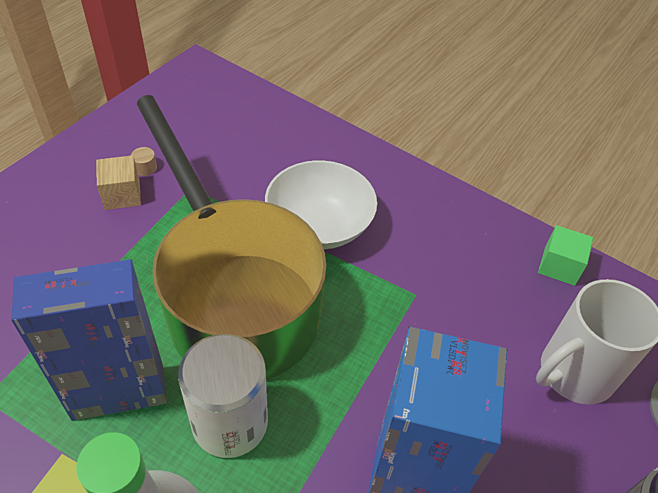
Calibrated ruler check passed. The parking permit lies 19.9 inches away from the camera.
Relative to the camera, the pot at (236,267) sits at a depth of 29.9 inches.
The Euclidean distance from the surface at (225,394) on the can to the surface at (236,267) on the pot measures 9.3 inches.
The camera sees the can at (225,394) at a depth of 21.5 inches.
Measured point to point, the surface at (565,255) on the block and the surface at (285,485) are 15.5 inches apart.
